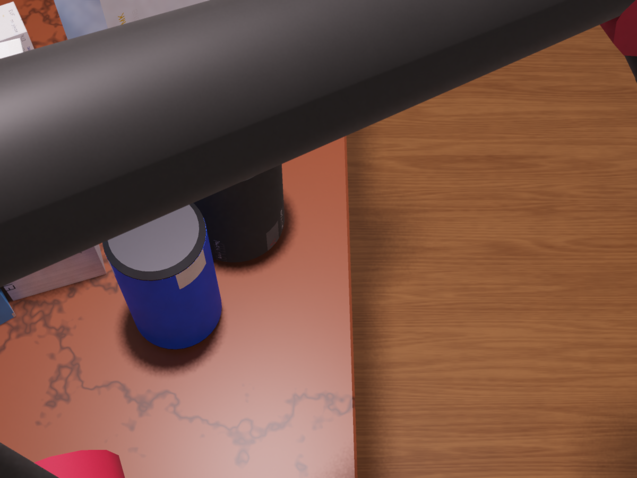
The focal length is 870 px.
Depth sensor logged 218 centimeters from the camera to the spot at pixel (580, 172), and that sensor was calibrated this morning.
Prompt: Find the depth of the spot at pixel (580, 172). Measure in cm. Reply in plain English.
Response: The stated value is 218 centimeters.

